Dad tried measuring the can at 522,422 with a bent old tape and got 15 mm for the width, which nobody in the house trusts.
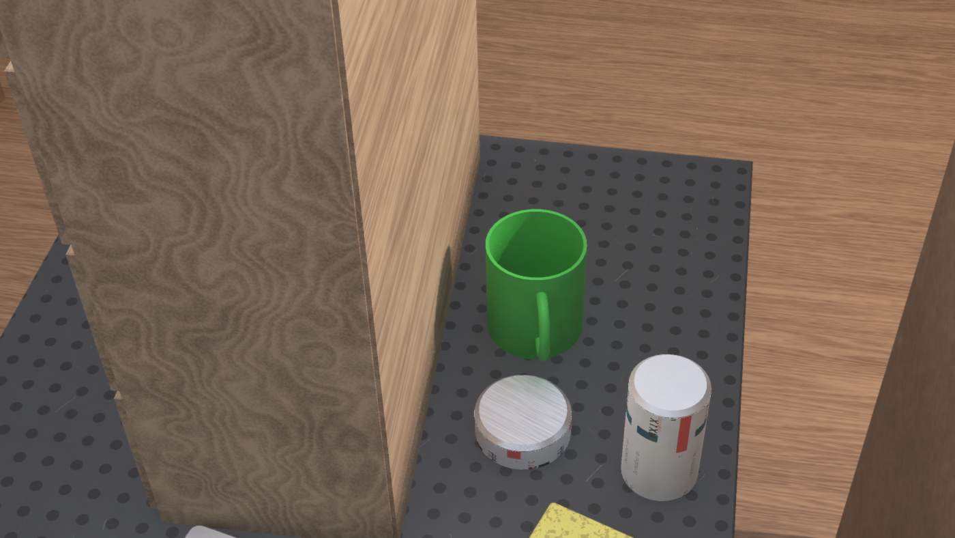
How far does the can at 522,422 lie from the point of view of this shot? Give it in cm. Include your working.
Actual span ~ 8.3 cm
Opposite edges: (475, 422), (571, 422)
Span in pixels = 571 - 475 = 96 px
Focal length ~ 1350 px
Depth = focal length * actual span / span in pixels = 1350 * 8.3 / 96 = 116.7 cm
